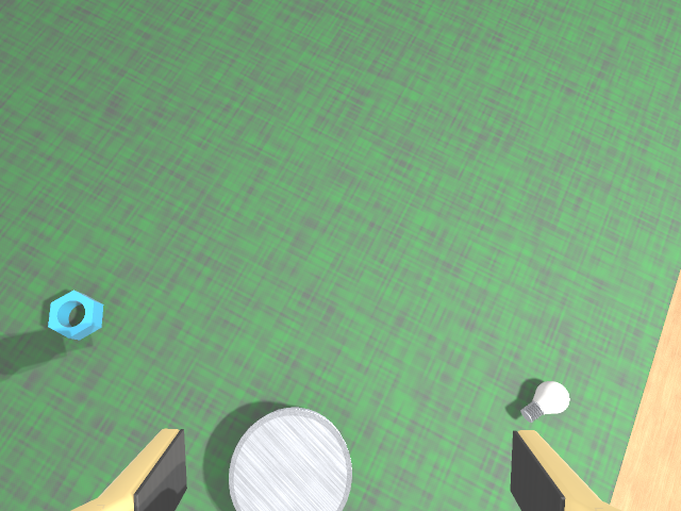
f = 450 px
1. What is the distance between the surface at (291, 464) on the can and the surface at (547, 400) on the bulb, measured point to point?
7.8 in
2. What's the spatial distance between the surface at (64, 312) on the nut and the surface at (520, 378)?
14.5 in
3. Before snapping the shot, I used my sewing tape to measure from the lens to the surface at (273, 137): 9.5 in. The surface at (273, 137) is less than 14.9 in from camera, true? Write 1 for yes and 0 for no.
1
